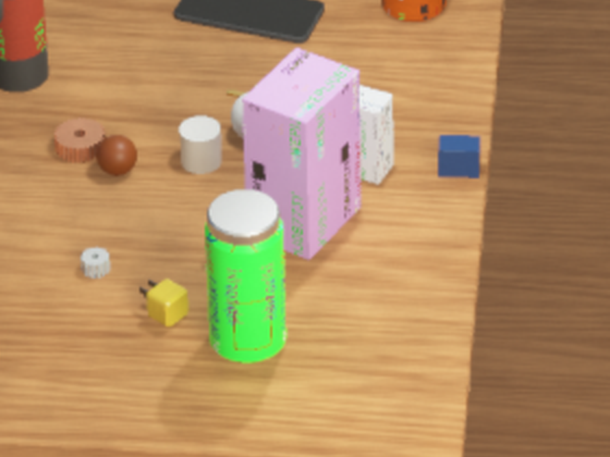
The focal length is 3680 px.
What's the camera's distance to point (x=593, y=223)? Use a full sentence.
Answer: The depth of point (x=593, y=223) is 15.1 feet.
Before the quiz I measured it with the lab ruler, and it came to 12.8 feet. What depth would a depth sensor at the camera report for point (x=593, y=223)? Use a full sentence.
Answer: Point (x=593, y=223) has a depth from the camera of 12.8 feet.
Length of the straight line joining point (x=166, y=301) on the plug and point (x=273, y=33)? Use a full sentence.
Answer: Measured in 3D, the distance from point (x=166, y=301) on the plug to point (x=273, y=33) is 1.2 feet.
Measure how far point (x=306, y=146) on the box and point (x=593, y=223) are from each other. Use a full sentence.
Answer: Point (x=306, y=146) on the box and point (x=593, y=223) are 3.6 feet apart.
